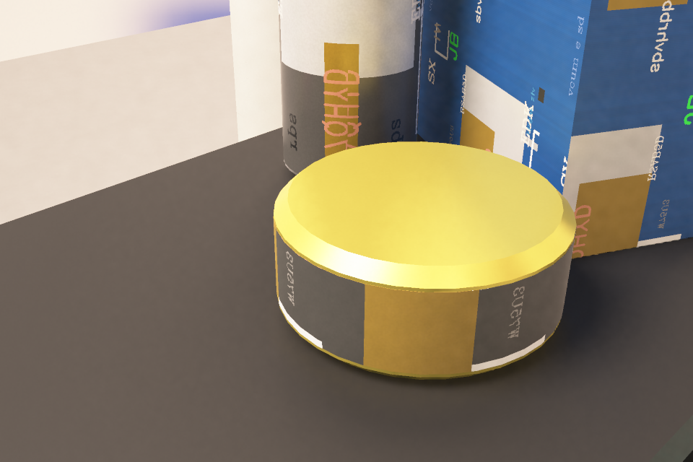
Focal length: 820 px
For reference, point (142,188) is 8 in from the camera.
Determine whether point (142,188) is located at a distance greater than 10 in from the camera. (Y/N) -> N
